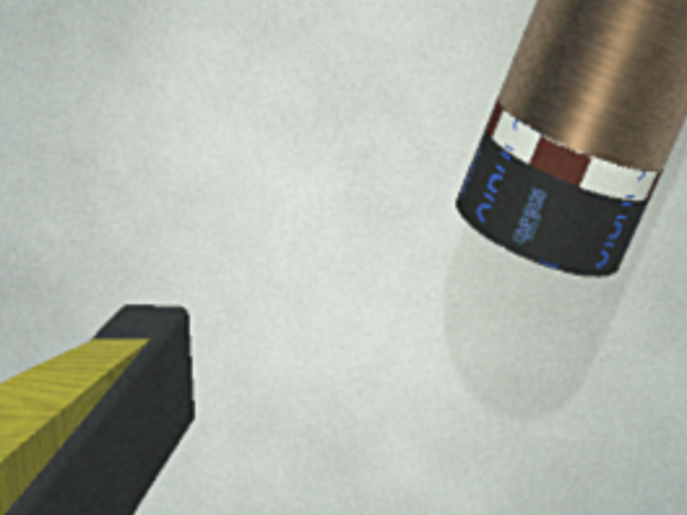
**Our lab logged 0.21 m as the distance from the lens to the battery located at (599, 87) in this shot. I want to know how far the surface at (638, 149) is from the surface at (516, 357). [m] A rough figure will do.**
0.06

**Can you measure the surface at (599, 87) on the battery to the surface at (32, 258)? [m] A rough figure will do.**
0.13

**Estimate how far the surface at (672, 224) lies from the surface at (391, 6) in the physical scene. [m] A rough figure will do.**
0.07

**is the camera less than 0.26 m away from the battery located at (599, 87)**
Yes.

